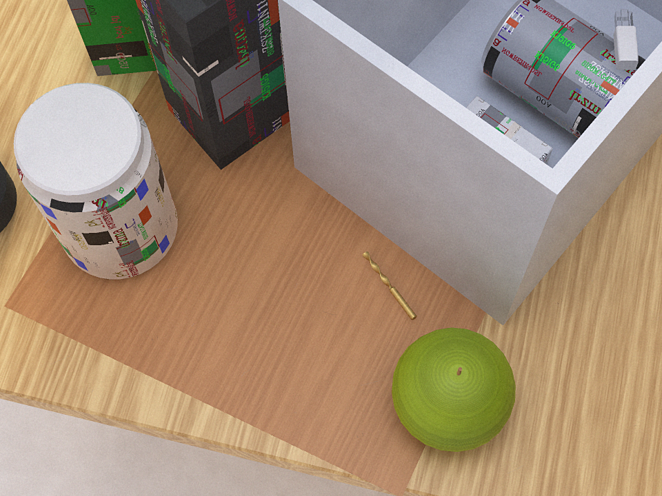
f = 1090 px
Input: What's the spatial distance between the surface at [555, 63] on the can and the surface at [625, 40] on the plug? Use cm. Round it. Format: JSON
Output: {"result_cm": 5}
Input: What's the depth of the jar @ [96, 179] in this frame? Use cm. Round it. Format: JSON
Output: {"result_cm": 67}
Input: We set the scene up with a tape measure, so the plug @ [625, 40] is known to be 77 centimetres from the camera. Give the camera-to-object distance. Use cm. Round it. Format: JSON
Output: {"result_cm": 77}
